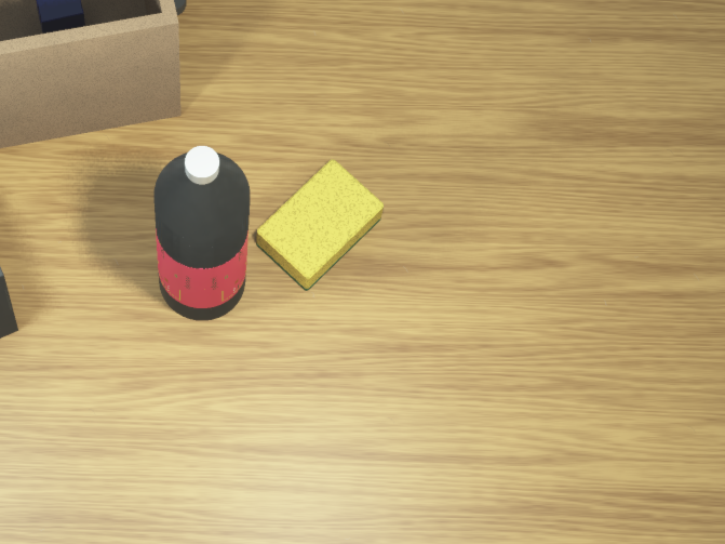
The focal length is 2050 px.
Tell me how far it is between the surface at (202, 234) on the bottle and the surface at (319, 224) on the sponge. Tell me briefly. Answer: About 0.8 feet.
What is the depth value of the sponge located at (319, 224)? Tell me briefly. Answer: Its depth is about 6.8 feet.
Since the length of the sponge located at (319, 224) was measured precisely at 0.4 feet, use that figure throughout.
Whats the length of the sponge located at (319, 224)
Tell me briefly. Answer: According to the information above, 0.4 feet.
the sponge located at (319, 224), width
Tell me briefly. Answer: 0.3 feet wide.
